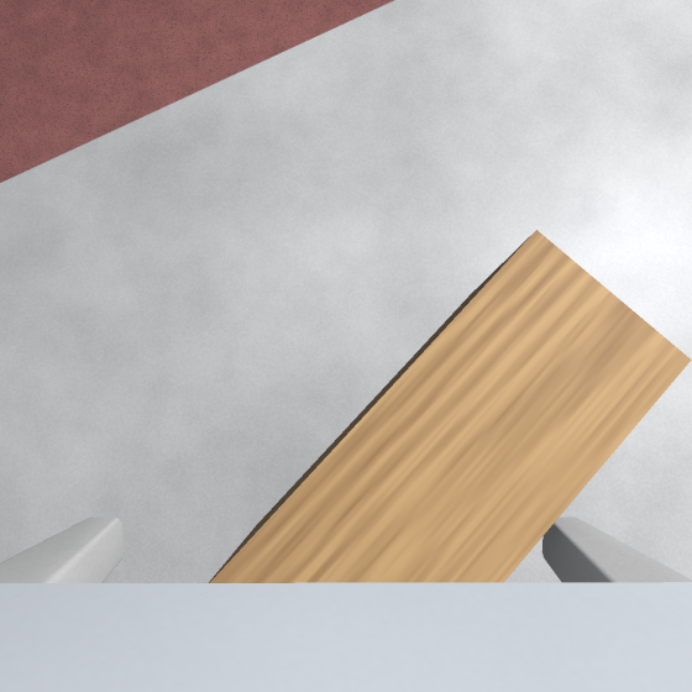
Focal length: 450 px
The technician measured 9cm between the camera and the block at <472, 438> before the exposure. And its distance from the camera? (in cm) 9cm
